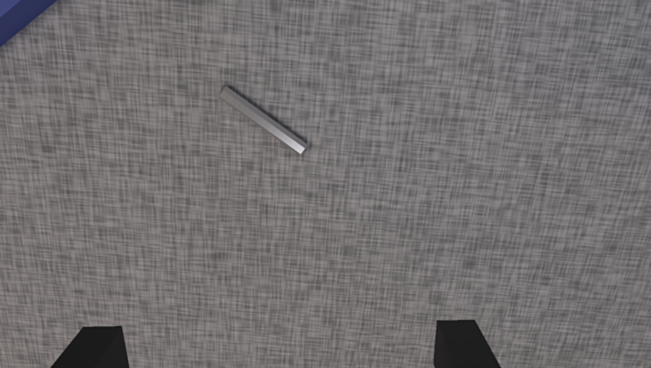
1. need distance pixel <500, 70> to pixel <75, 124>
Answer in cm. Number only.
30.2
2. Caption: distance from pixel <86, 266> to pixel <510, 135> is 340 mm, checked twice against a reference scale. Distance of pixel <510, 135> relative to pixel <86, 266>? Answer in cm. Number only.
34
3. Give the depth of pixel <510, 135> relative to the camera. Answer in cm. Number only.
32.2
